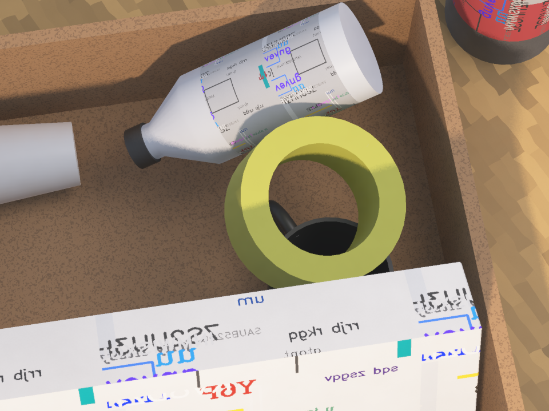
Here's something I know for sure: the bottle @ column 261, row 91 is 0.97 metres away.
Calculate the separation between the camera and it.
0.97 metres
